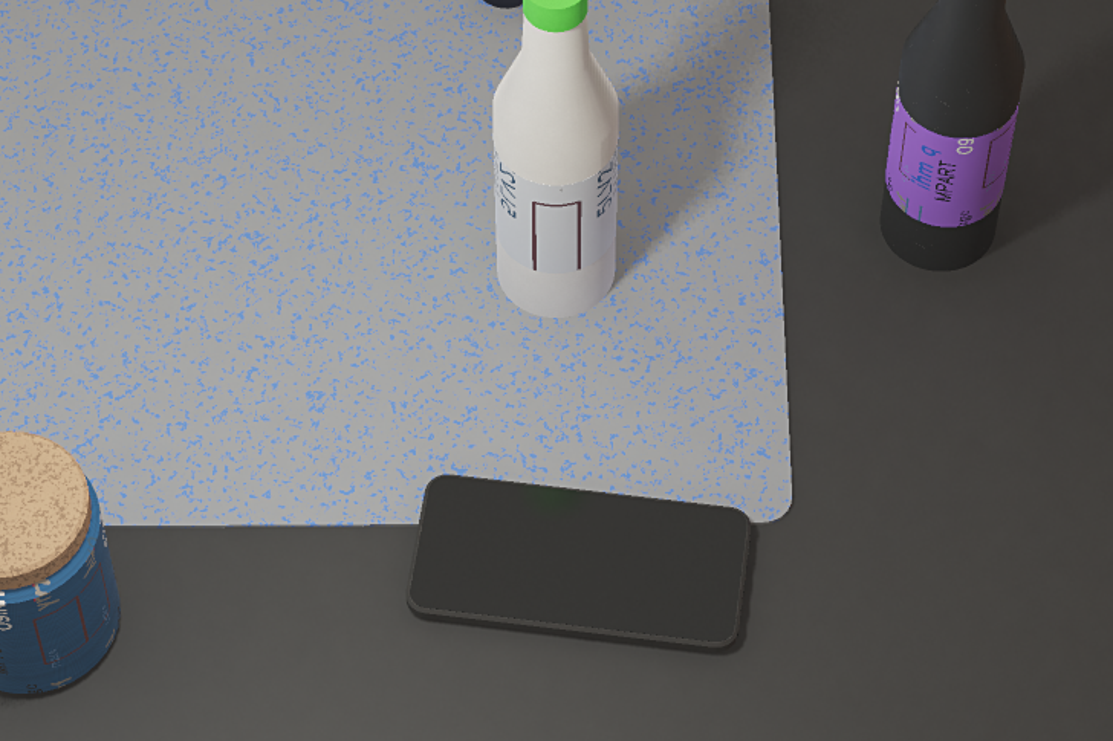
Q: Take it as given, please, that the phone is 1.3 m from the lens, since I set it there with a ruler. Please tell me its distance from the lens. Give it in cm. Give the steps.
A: Distance from the camera = 130.0 cm (from the question)
There's nothing to calculate: the depth is 130.0 cm.
